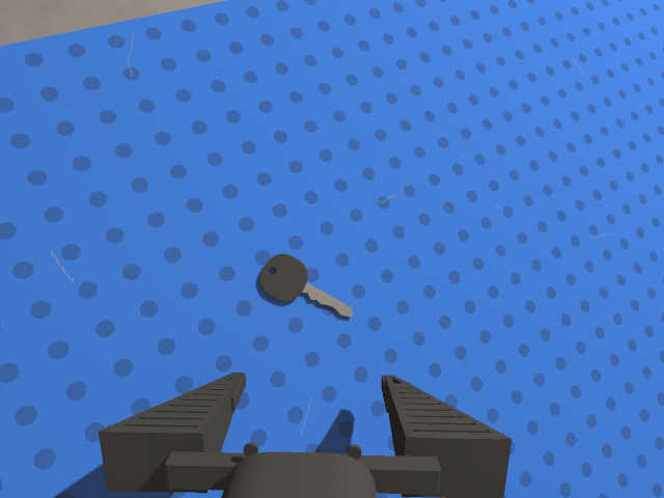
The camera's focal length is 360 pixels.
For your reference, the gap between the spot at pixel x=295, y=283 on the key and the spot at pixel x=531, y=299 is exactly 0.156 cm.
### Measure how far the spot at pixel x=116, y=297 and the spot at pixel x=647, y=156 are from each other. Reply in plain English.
~0.388 m

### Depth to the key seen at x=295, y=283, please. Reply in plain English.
It's 0.196 m away.

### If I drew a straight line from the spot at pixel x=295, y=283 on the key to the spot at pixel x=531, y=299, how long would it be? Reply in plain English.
I think there's been a mix-up: it looks like 0.156 m, not 0.156 cm.

